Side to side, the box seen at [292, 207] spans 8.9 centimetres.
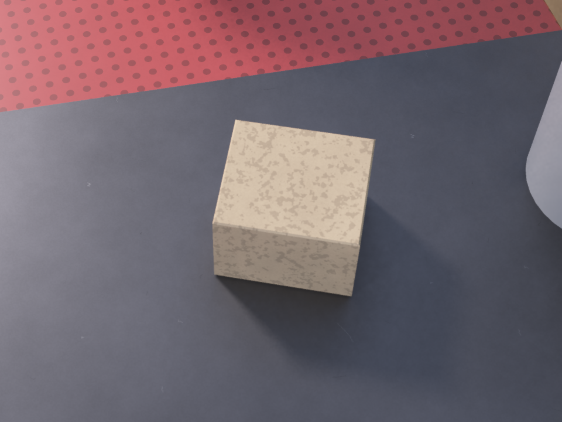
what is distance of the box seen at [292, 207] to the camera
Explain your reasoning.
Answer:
Real size: about 8.9 cm (from the question)
Edges: (219, 195), (364, 218)
Apparent size = sqrt((364 - 219)^2 + (218 - 195)^2) = 147 px
Focal length: about 1210 px
Depth = focal length * real size / apparent size = 1210 * 8.9 / 147 = 73.3 cm
